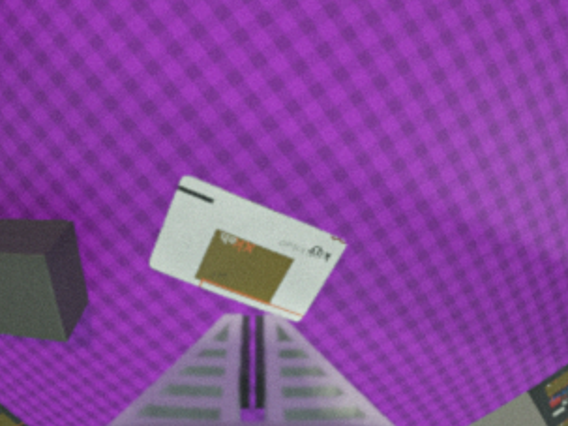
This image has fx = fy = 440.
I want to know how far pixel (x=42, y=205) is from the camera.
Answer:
Somewhere near 7.9 inches.
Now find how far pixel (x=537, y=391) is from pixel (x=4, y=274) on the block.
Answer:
~63.6 inches
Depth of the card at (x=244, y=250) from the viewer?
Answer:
I'd estimate 8.4 inches.
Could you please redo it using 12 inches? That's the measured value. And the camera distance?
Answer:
According to the information above, 12 inches.
